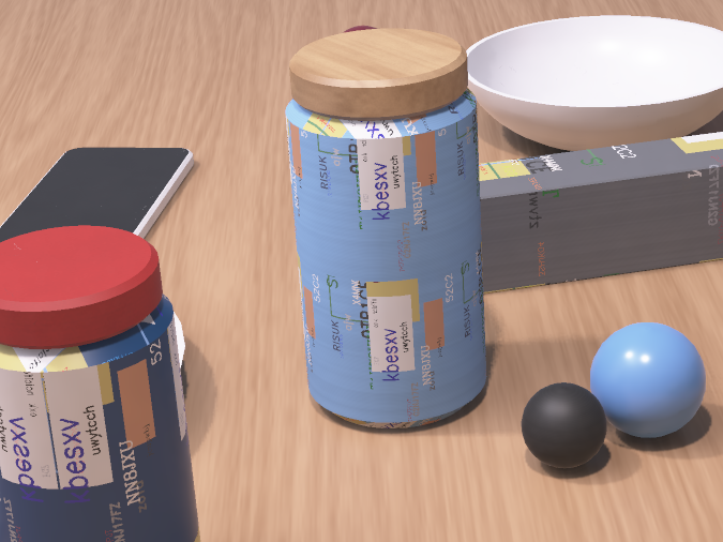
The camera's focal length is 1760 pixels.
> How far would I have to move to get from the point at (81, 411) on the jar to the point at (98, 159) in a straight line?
44.7 cm
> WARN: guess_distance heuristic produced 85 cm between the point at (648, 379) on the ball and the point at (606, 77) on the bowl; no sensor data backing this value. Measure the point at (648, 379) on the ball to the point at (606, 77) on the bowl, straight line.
39.6 cm
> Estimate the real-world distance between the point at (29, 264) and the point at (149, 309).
3.9 cm
